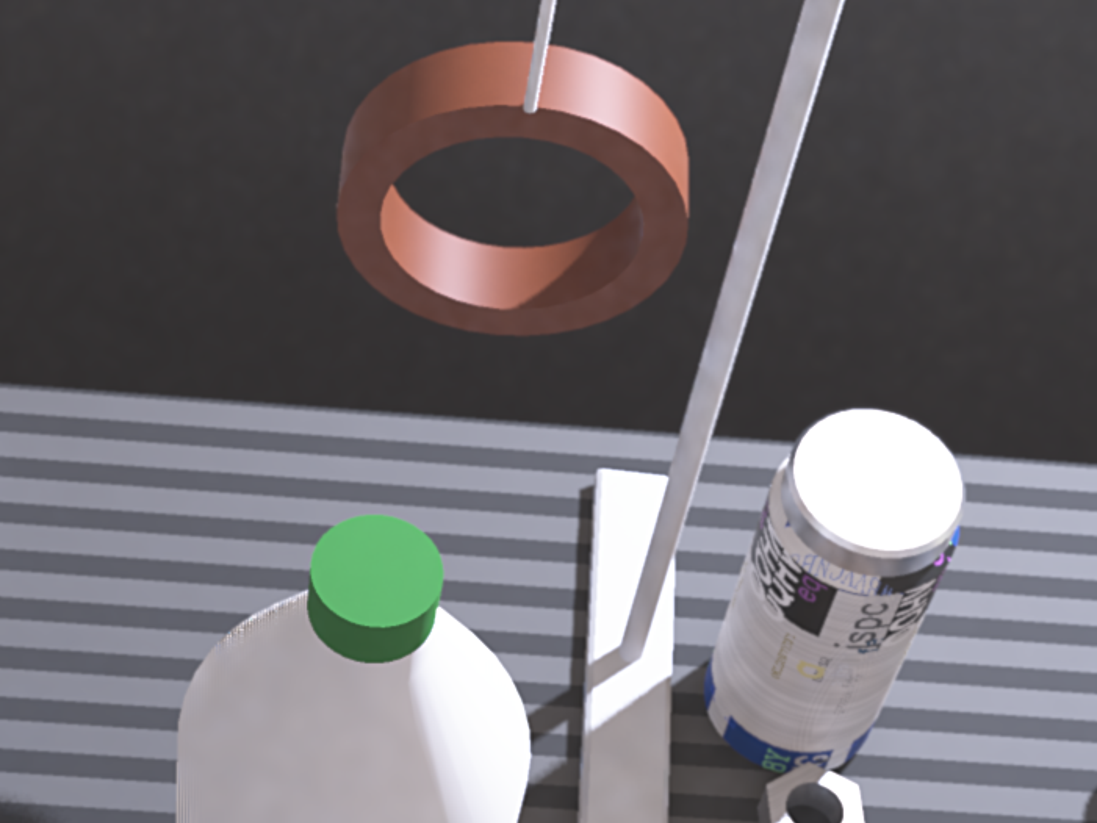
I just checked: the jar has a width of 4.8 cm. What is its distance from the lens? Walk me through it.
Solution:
Actual span ≈ 4.8 cm (your figure)
Edges: (748, 553), (916, 630)
Apparent span = √((916 − 748)² + (630 − 553)²) = 185 px
Focal length ≈ 2550 px
Depth = focal length × actual span ÷ apparent span = 2550 × 4.8 ÷ 185 = 66.2 cm
